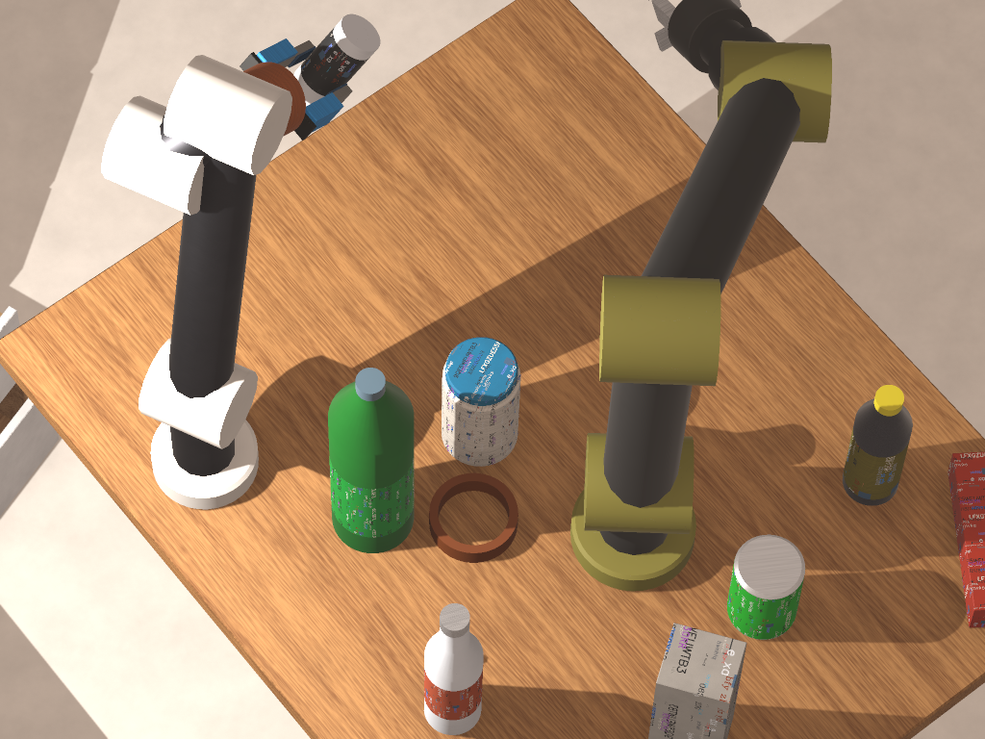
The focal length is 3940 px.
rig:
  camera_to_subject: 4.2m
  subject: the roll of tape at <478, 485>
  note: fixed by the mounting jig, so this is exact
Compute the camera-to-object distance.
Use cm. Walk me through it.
Depth ≈ 420.0 cm (as stated)
So the depth is 420.0 cm.
